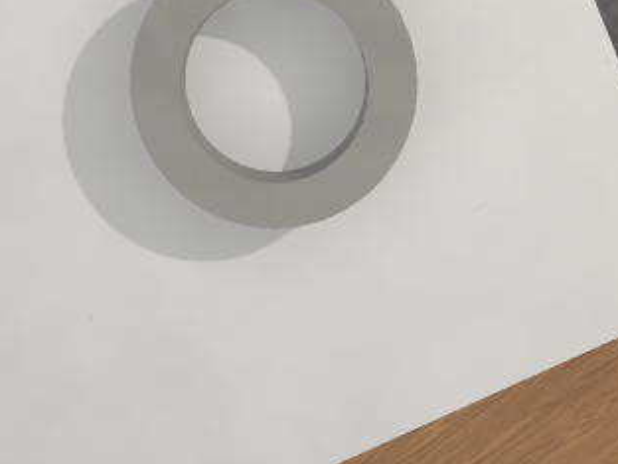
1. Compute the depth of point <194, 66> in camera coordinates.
It's roughly 0.405 m from the lens.
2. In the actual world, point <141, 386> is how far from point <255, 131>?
Looks like 0.131 m.
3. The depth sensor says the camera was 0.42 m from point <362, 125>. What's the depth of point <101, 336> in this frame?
It's 0.472 m away.
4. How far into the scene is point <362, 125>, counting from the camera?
The camera is 0.42 m from point <362, 125>.
